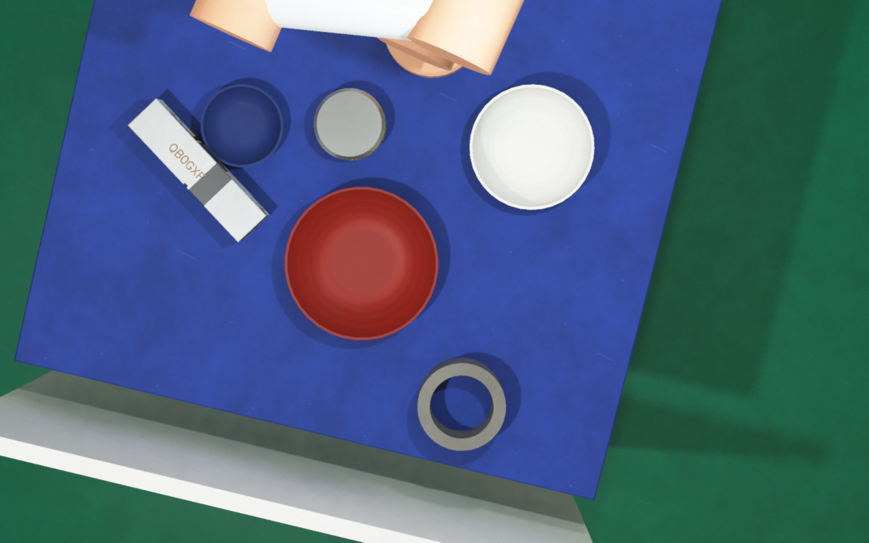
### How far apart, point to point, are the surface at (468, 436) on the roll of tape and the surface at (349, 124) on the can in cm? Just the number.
40

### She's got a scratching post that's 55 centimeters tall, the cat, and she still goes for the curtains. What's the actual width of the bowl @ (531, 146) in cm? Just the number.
15

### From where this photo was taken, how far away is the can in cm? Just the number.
157

